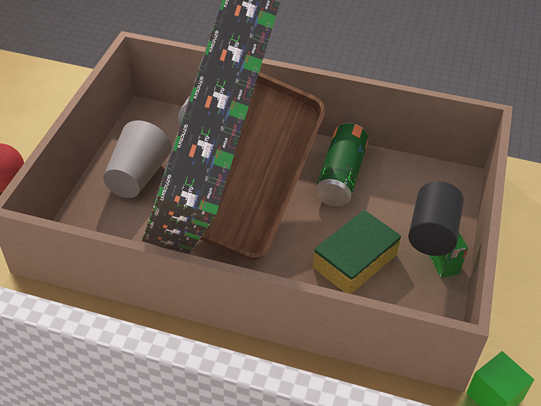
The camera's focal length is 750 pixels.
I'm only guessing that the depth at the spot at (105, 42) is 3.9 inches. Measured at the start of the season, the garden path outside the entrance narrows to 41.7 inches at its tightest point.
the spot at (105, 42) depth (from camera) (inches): 104.8
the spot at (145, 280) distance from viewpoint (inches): 36.1
